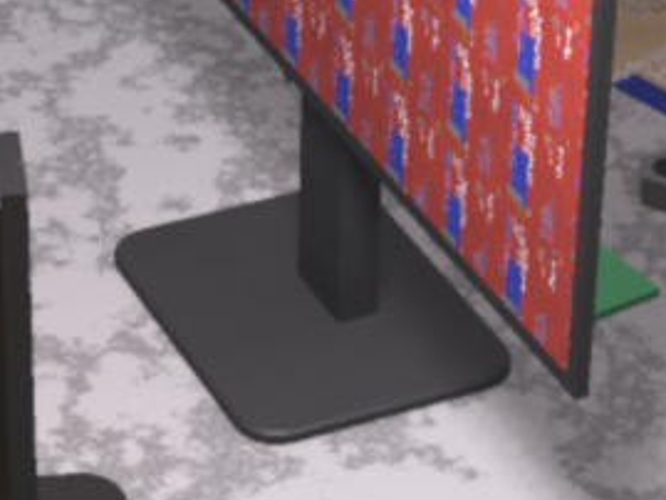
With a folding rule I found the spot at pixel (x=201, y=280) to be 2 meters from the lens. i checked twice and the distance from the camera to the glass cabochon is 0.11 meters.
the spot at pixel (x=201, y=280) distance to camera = 2 meters
